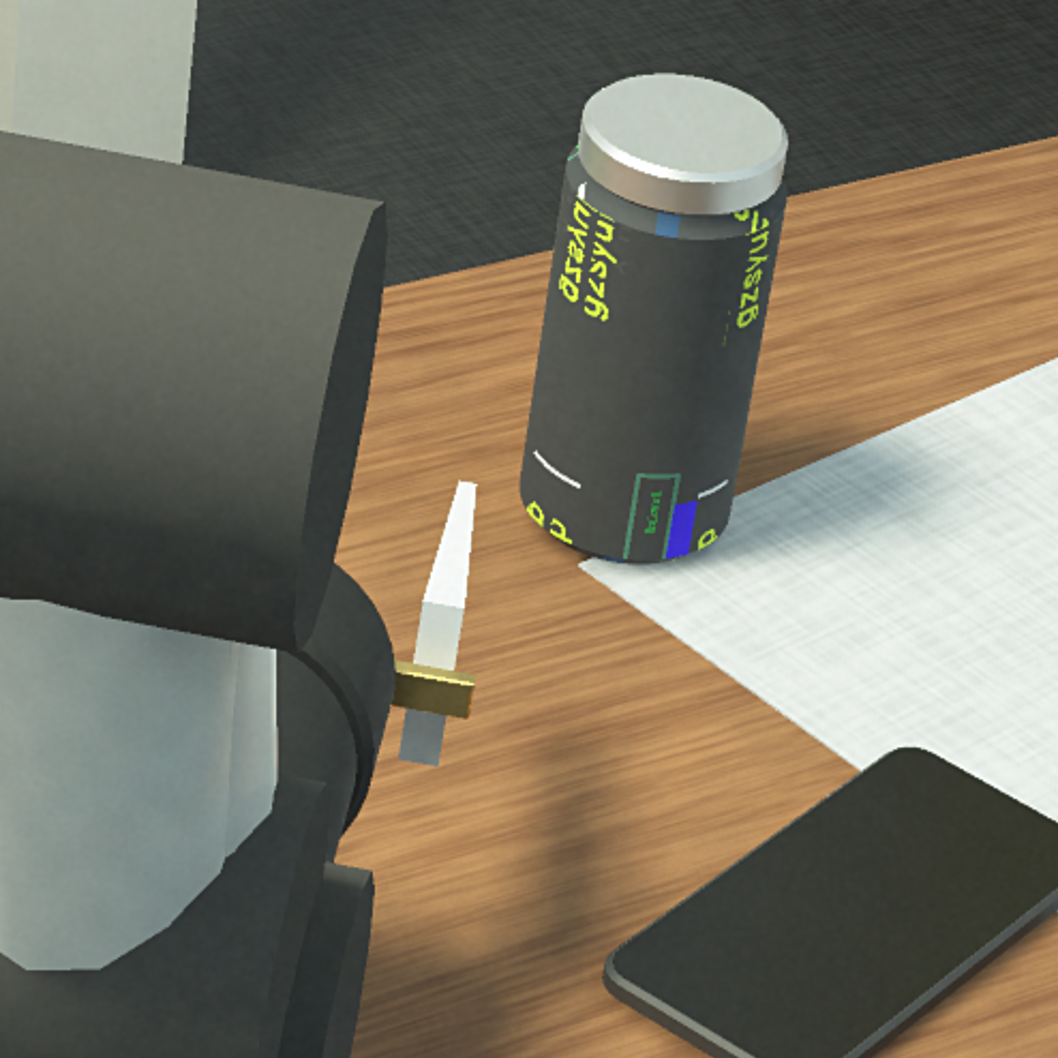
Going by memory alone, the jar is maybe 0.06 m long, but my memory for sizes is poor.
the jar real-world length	0.15 m
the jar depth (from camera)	1.43 m
